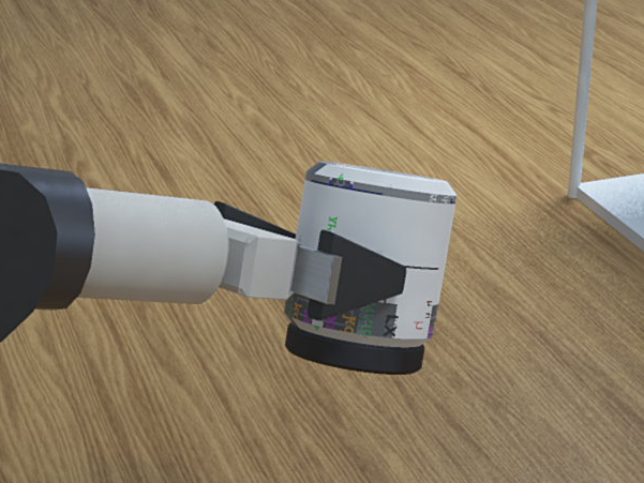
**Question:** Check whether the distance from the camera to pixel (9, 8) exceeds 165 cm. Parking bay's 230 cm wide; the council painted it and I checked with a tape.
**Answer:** yes

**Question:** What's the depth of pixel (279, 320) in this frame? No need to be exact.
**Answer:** about 126 cm

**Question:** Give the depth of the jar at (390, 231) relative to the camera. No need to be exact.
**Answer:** about 74 cm

